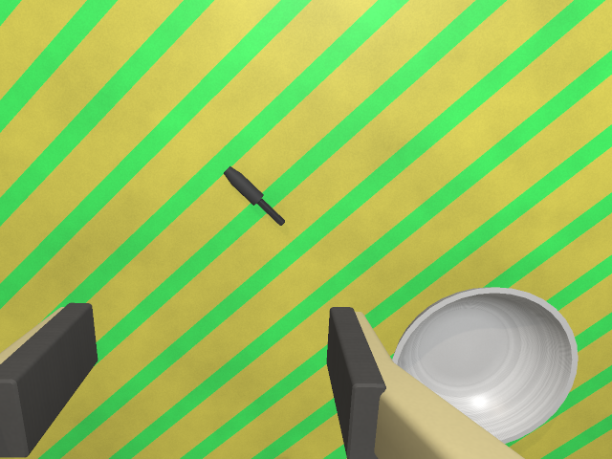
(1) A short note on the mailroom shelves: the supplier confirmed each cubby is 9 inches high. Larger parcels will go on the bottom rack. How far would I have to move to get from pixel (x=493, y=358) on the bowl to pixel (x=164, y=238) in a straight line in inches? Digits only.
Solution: 8
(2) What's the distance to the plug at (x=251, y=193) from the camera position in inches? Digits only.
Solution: 8
